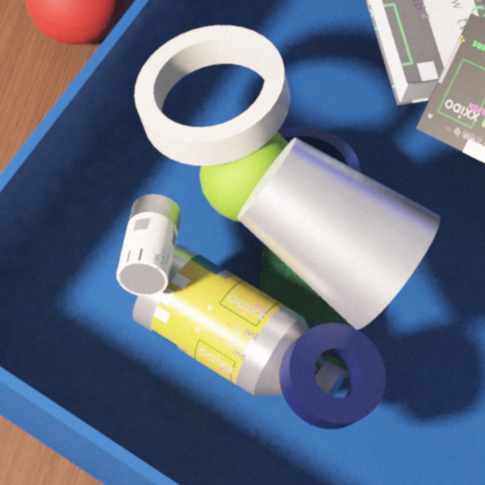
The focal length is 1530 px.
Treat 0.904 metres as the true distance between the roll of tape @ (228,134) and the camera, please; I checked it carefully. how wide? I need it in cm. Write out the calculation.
Distance from the camera = 90.4 cm (from the question)
Edges: (139, 114), (286, 77)
Apparent size = √((286 - 139)² + (114 - 77)²) = 152 px
True size = distance from the camera × apparent size / focal length = 90.4 × 152 / 1530 = 9.0 cm
